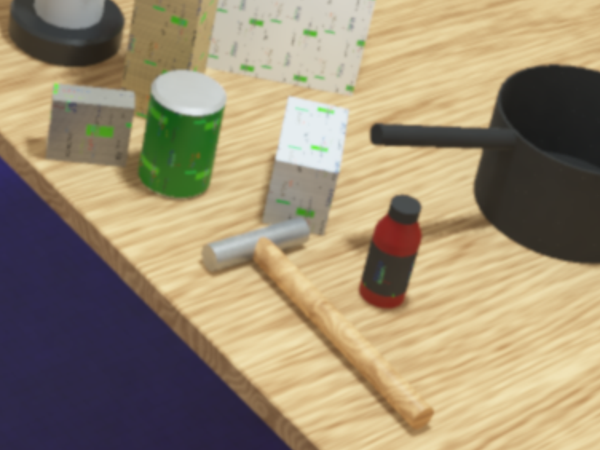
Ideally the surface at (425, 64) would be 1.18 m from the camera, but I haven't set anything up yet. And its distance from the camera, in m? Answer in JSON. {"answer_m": 2.07}
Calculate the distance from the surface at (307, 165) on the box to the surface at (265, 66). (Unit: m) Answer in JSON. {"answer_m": 0.27}
